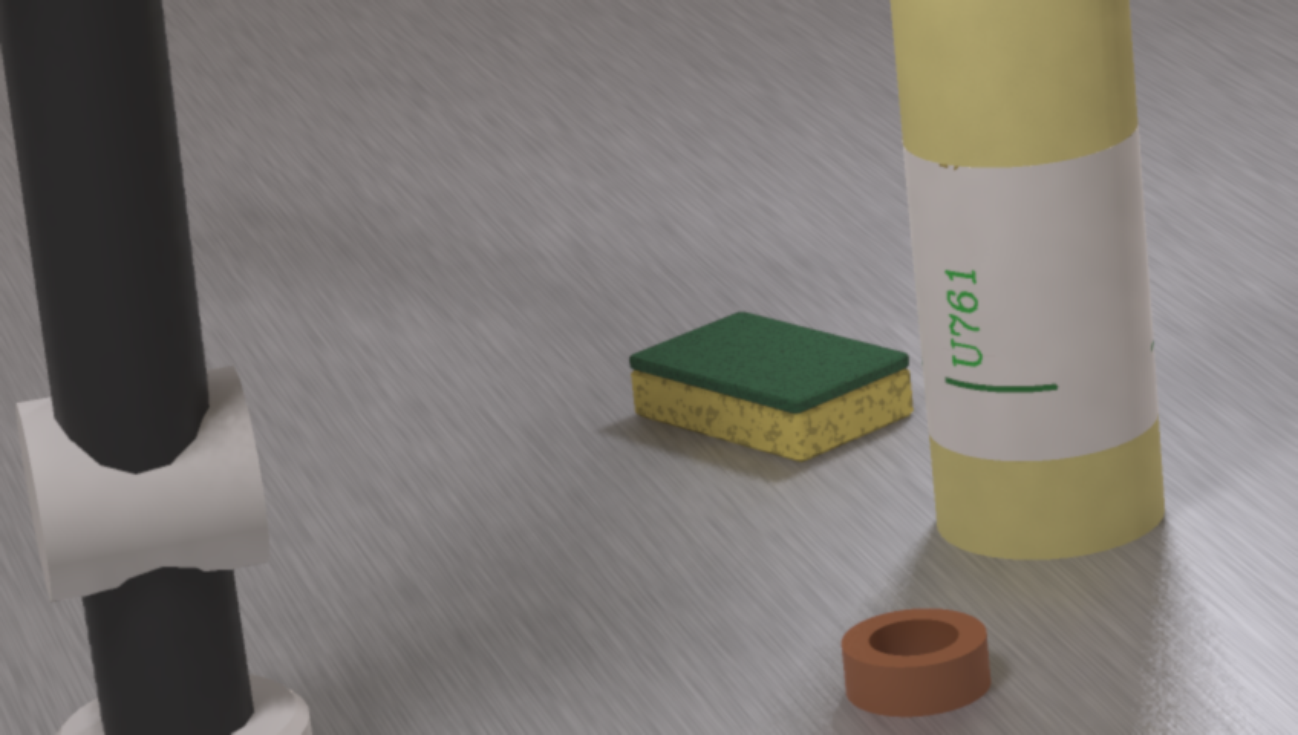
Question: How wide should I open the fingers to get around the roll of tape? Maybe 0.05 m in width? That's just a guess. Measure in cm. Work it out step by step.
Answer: Depth ≈ 156.2 cm
Edges: (843, 668), (988, 656)
Size in the image = sqrt((988 - 843)^2 + (668 - 656)^2) = 145 px
Focal length ≈ 4460 px
Actual size = depth * size in the image / focal length = 156.2 * 145 / 4460 = 5.1 cm
